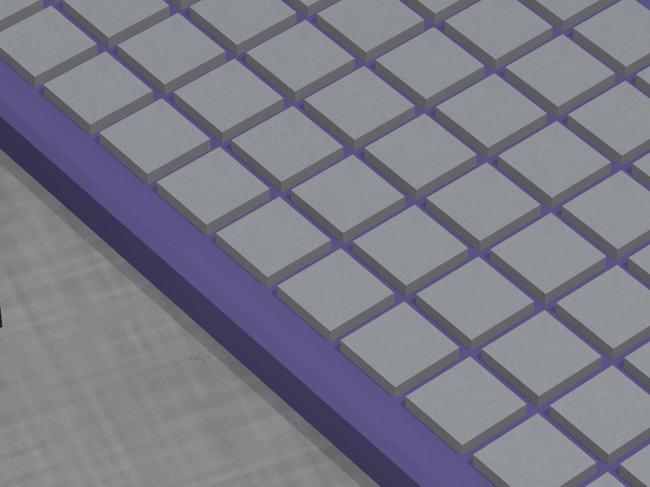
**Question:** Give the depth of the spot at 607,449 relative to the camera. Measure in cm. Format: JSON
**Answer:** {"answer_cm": 61.9}

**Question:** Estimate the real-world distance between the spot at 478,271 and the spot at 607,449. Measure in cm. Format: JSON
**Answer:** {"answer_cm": 5.1}

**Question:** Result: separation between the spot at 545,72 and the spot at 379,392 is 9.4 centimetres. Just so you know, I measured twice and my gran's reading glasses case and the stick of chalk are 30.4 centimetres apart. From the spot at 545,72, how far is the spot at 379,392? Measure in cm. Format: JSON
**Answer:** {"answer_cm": 9.4}

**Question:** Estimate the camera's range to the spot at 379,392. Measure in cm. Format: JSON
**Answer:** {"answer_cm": 63.7}

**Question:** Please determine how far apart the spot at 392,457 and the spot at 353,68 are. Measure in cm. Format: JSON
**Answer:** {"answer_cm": 10.7}

